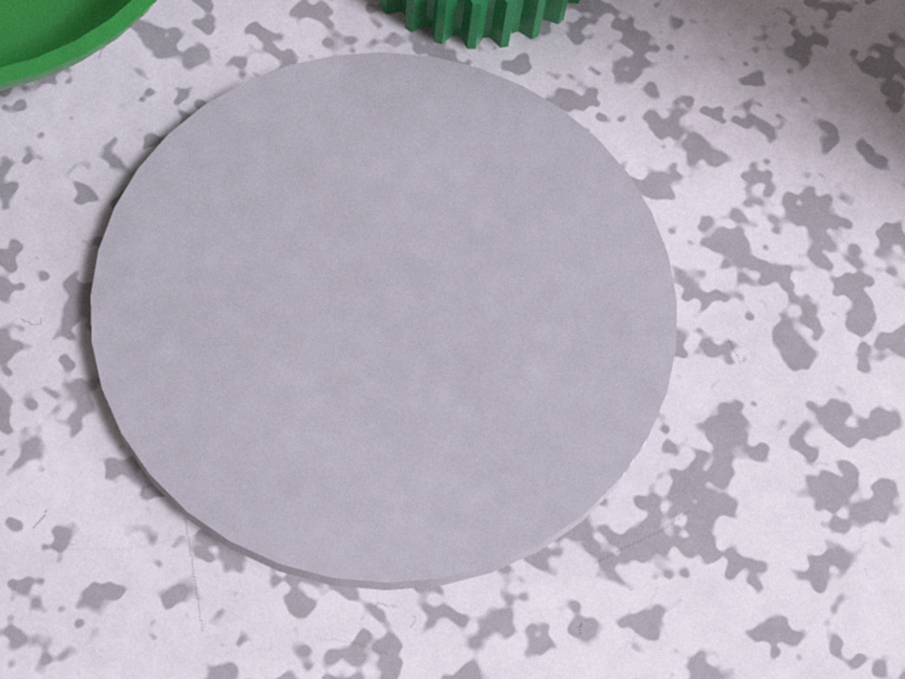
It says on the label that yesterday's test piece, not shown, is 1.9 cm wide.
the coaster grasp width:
9.3 cm
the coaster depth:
27.4 cm
